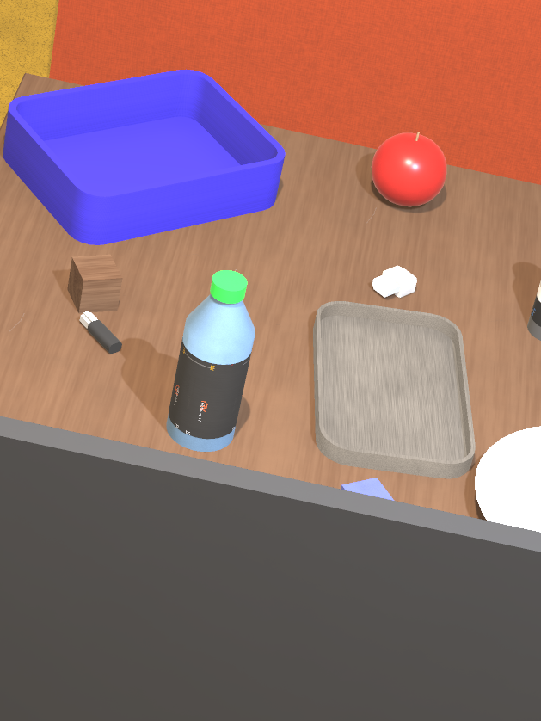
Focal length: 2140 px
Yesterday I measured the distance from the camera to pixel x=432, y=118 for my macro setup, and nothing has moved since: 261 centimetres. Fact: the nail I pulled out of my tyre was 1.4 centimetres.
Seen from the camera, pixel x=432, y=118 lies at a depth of 261 centimetres.
